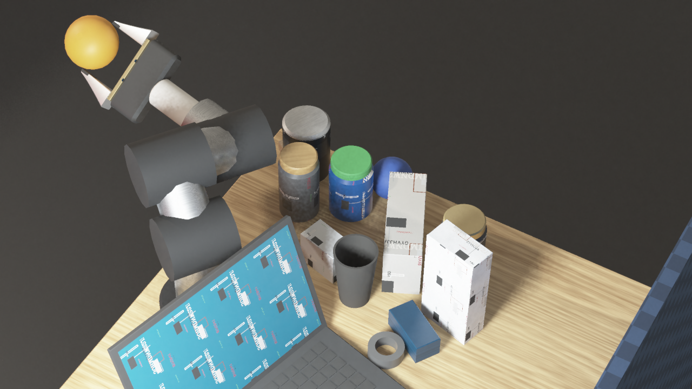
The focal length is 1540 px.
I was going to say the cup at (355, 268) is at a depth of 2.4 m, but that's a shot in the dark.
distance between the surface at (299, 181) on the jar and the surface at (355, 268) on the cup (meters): 0.19
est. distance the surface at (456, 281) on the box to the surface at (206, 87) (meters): 1.64
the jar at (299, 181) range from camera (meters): 2.29
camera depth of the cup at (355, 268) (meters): 2.17
